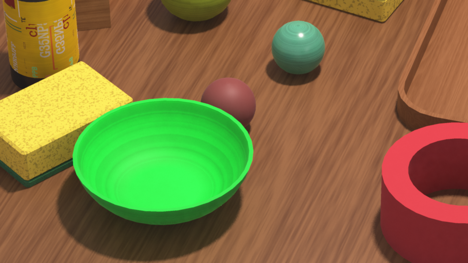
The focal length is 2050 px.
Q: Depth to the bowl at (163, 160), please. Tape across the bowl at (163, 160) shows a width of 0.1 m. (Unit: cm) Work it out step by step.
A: Physical size = 10.0 cm (as stated)
Edges: (73, 161), (251, 161)
Size in the image = 251 - 73 = 178 px
Depth = focal length * physical size / size in the image = 2050 * 10.0 / 178 = 115.2 cm
